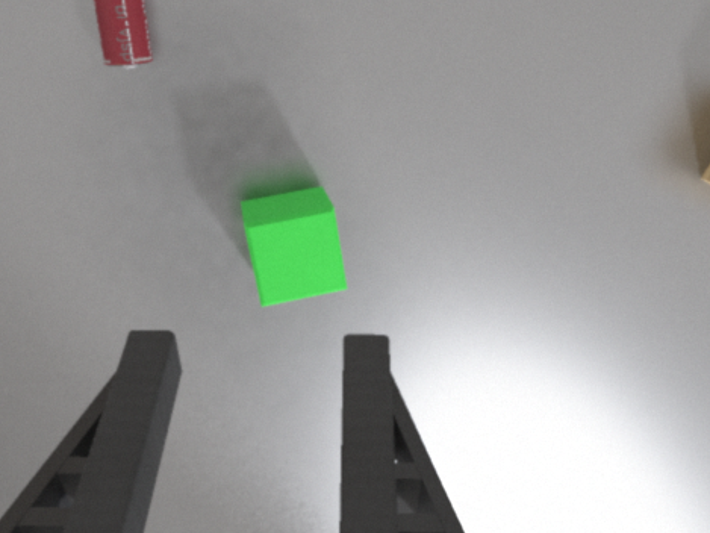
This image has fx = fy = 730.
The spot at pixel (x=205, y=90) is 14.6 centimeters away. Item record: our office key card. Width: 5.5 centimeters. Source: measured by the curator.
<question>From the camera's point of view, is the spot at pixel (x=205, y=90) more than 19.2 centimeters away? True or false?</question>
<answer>false</answer>
